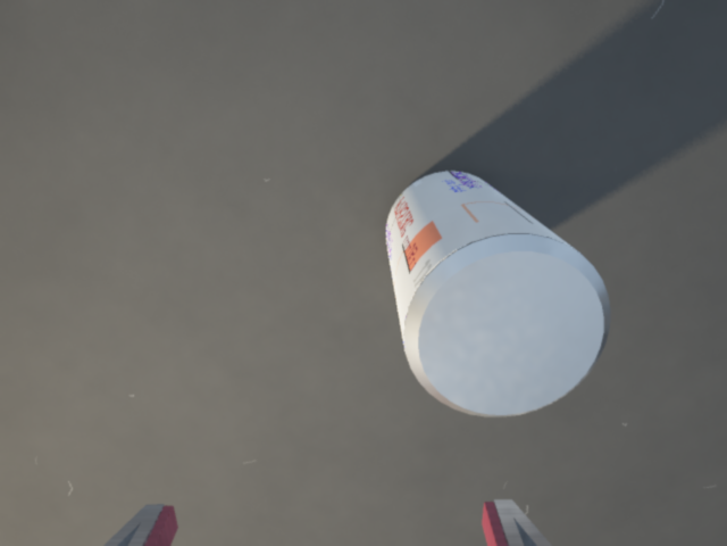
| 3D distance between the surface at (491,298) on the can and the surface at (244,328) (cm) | 18 |
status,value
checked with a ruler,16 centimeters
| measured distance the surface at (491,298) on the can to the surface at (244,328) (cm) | 16 |
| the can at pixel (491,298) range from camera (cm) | 13 |
